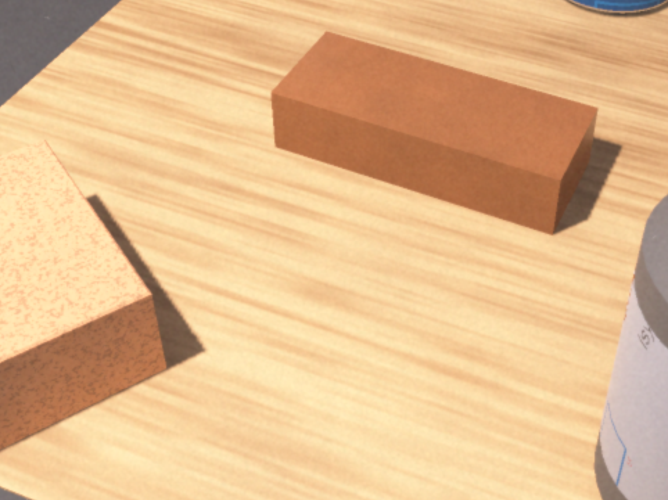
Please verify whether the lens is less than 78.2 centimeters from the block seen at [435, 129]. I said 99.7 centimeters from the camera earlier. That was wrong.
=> Yes
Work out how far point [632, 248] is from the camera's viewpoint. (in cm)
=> 40.2
